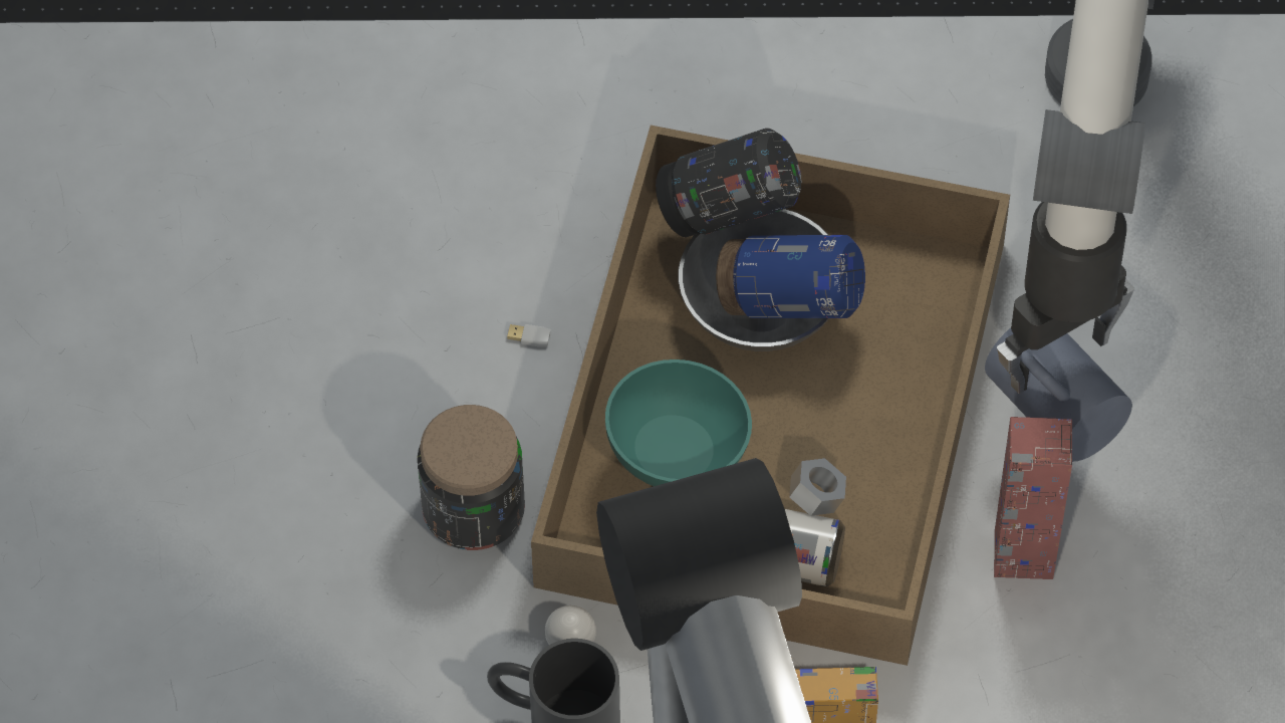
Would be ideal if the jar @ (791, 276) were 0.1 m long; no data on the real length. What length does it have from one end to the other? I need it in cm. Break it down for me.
Depth ≈ 333.8 cm
Opposite edges: (716, 276), (864, 276)
Span in the image = 864 − 716 = 148 px
Focal length ≈ 4170 px
Actual span = depth × span in the image / focal length = 333.8 × 148 / 4170 = 11.8 cm
